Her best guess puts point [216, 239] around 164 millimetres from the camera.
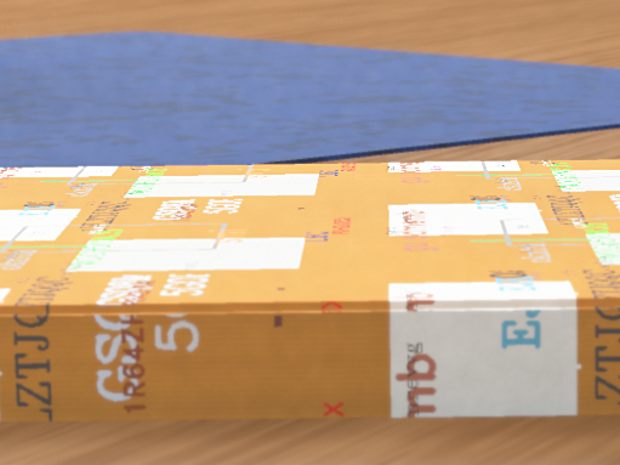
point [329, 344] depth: 253 millimetres
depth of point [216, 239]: 297 millimetres
